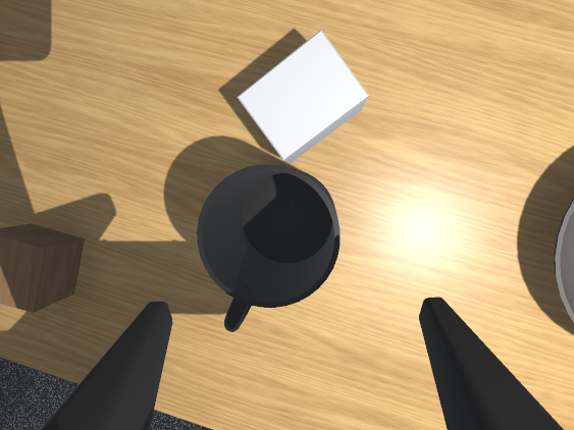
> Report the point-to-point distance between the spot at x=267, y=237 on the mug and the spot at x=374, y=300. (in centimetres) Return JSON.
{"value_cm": 10}
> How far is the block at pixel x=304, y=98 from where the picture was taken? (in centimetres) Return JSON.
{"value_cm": 25.8}
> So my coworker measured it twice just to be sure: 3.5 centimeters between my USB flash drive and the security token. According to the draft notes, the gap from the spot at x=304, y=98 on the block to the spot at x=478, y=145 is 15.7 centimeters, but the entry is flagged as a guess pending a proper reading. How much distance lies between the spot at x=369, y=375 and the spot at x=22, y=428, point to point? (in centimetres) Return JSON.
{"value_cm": 151.9}
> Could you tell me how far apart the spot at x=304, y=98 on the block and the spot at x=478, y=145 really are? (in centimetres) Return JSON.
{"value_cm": 14.3}
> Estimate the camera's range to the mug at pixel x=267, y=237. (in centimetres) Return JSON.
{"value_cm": 32.1}
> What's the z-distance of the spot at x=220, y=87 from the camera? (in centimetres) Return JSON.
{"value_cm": 31.8}
